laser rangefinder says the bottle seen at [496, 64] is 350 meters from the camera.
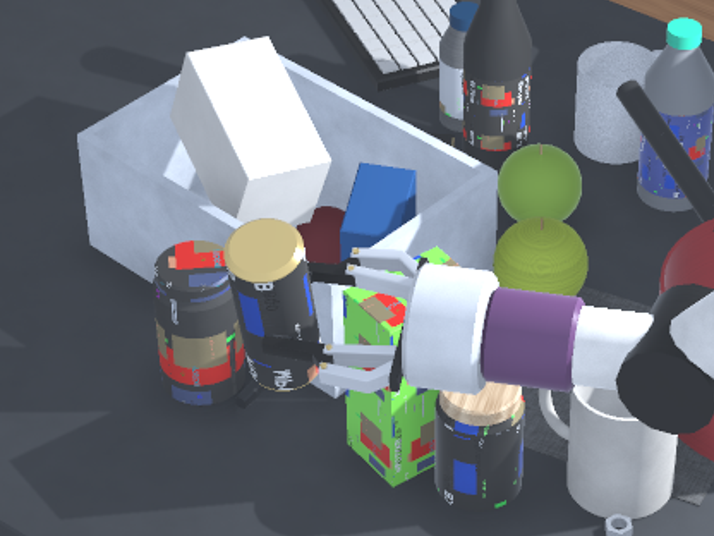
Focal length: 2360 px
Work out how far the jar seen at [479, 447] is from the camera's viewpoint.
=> About 1.78 meters.
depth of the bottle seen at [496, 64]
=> Roughly 2.07 meters. The 350 meters figure must have the wrong number or unit.
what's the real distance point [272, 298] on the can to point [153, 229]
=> About 0.47 meters.
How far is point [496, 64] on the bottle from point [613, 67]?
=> About 0.17 meters.
